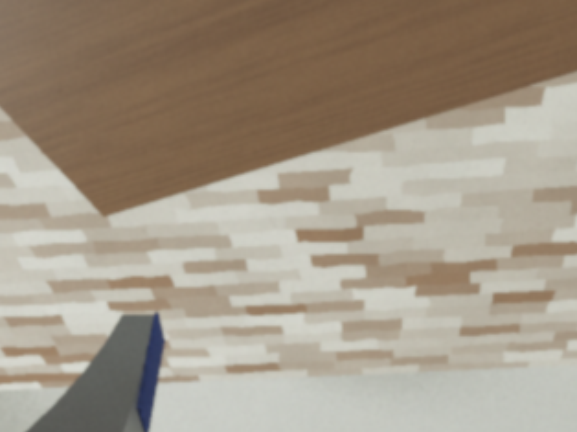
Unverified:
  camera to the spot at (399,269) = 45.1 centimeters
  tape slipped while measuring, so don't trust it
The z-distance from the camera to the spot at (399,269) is 54.4 centimeters.
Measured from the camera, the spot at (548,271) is 54.2 centimeters away.
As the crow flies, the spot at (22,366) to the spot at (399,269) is 32.7 centimeters.
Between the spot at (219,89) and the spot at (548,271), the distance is 27.1 centimeters.
